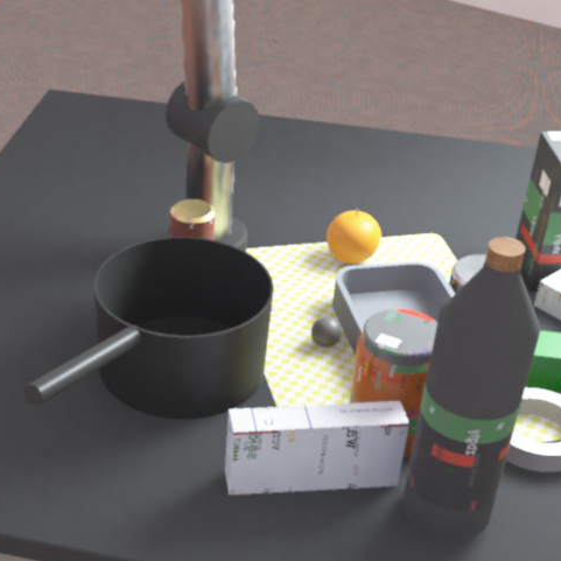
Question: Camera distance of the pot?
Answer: Approximately 140.3 cm.

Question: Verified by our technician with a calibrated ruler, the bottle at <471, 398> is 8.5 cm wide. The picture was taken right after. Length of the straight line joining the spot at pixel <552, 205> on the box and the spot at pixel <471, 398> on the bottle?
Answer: I get 48.1 cm.

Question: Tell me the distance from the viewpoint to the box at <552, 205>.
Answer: That's 139.3 cm.

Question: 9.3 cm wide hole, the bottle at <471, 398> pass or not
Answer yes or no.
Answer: Yes.

